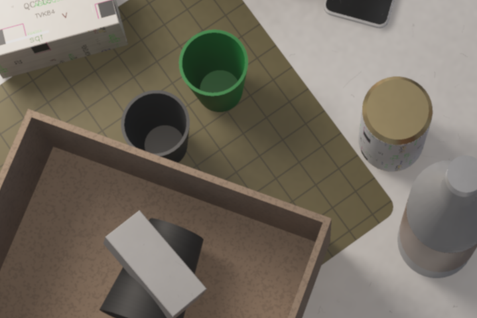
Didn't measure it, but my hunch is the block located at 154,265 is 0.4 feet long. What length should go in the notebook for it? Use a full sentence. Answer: The true length of the block located at 154,265, not its pixel size, is 0.3 feet.
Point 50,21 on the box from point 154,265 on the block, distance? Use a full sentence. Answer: The 3D distance between point 50,21 on the box and point 154,265 on the block comes to 0.9 feet.
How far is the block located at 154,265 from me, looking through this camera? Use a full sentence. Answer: The z-distance from the camera to the block located at 154,265 is 4.4 feet.
